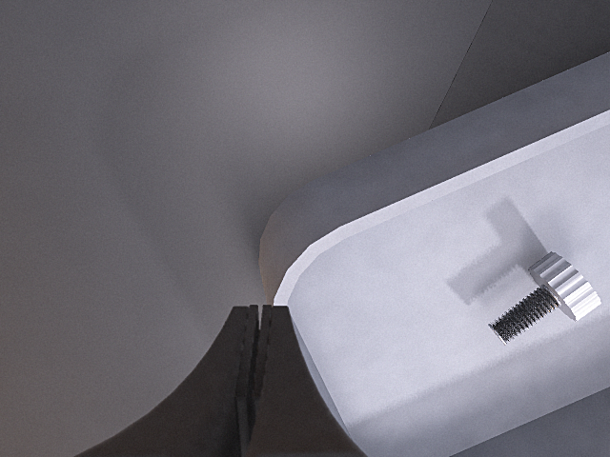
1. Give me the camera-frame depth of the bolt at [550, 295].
29 cm
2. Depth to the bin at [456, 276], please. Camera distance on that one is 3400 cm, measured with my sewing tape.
Roughly 30.1 cm. The 3400 cm figure must have the wrong number or unit.
